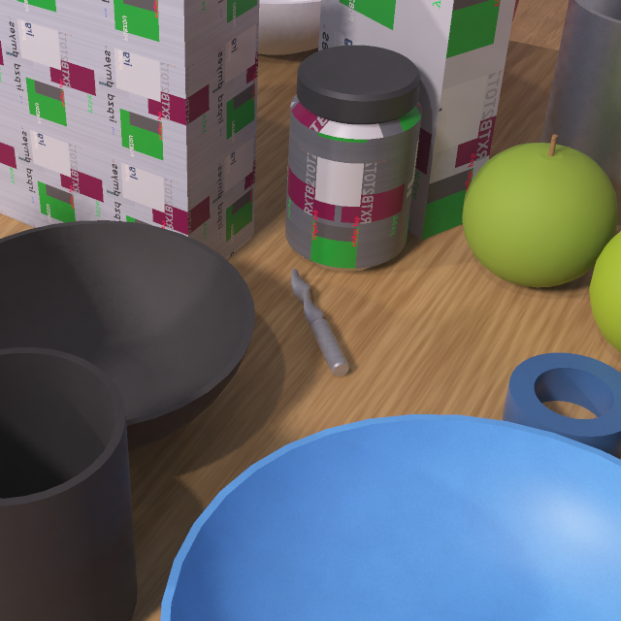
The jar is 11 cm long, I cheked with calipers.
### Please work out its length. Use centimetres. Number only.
11

